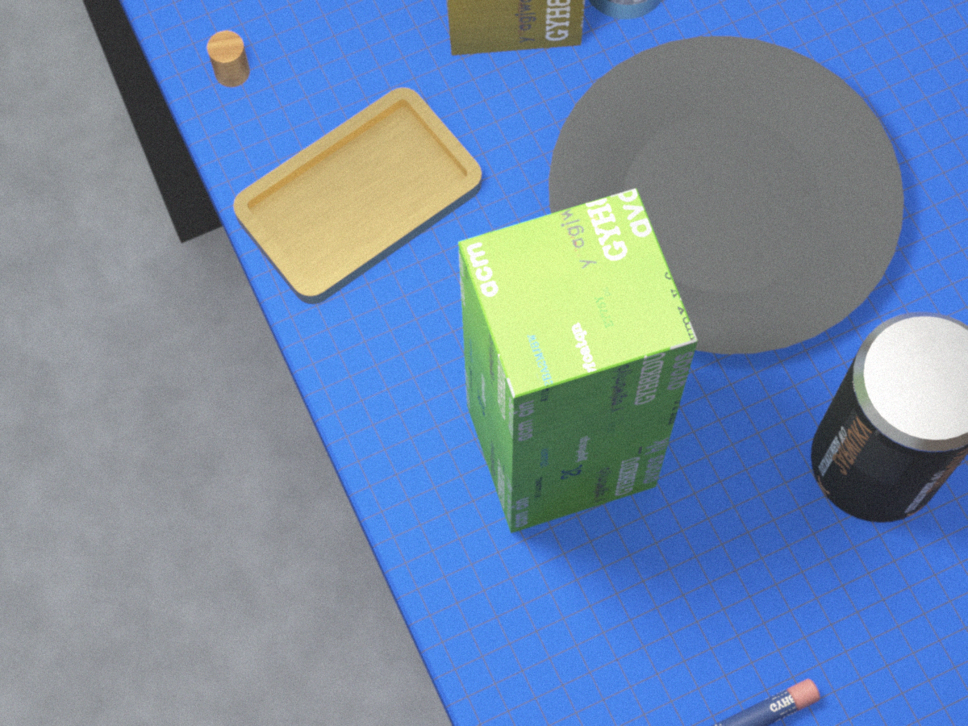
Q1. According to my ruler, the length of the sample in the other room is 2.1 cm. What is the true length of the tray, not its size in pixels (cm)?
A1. 12.1 cm.

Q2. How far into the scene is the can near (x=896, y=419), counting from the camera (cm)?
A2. 76.1 cm.

